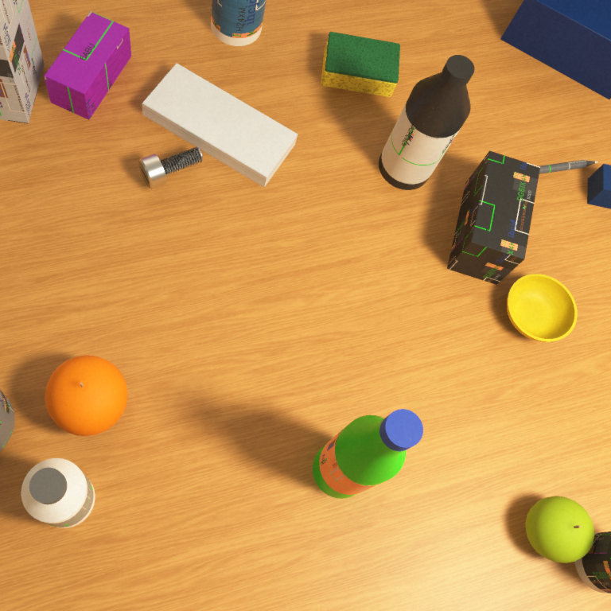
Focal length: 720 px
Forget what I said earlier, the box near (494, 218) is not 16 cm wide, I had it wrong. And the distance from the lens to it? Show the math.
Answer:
Actual size ≈ 8.8 cm
Endpoints: (460, 210), (530, 225)
Size in pixels = sqrt((530 - 460)^2 + (225 - 210)^2) = 72 px
Depth = focal length * actual size / size in pixels = 720 * 8.8 / 72 = 88.0 cm
